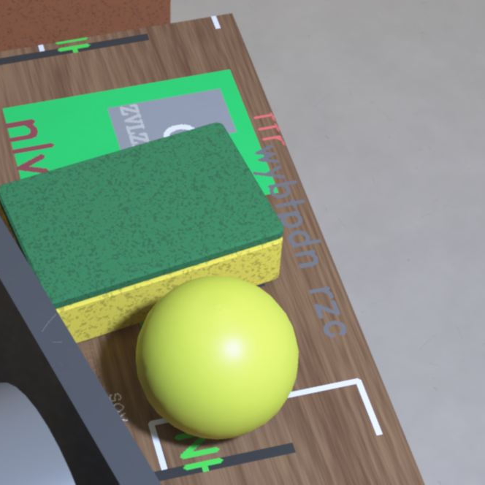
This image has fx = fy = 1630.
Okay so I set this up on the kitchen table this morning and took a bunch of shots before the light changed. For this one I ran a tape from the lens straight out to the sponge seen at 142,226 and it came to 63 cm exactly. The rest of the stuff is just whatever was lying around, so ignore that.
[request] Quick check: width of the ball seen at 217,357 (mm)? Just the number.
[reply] 57
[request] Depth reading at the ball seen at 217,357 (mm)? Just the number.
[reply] 563
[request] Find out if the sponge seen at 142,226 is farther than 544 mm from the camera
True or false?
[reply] true
